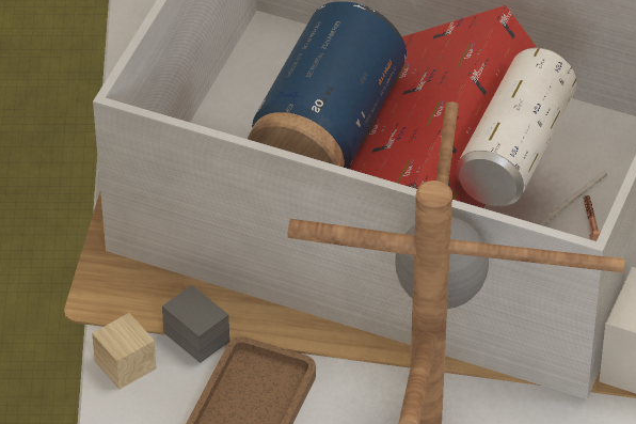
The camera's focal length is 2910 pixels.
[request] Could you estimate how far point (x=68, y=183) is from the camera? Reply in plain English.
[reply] Estimated at 3.61 m.
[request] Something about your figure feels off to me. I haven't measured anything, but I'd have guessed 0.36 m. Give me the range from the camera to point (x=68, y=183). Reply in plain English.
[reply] About 3.61 m.
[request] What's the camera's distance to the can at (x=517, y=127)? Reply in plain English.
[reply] Depth: 2.16 m.
